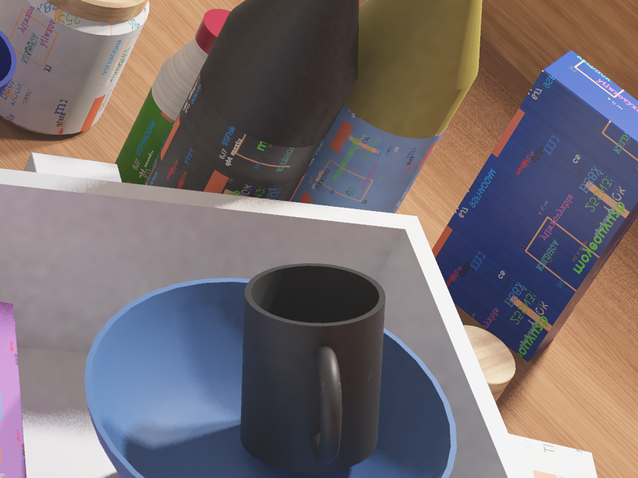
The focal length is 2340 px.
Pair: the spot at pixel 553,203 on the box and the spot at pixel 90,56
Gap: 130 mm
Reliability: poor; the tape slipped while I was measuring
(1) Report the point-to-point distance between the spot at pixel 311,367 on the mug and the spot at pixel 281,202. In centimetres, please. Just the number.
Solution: 16.4
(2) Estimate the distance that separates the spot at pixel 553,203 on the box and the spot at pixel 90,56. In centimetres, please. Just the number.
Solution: 28.4
